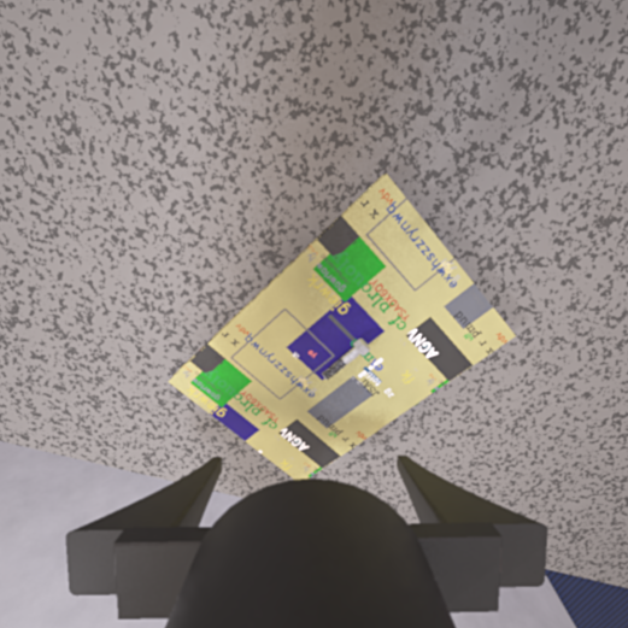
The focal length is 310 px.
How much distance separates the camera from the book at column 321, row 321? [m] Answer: 0.196
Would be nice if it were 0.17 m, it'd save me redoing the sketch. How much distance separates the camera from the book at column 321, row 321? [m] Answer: 0.196
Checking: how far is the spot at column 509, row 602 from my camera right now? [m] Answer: 0.618
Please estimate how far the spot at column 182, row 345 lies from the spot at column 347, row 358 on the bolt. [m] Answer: 0.112
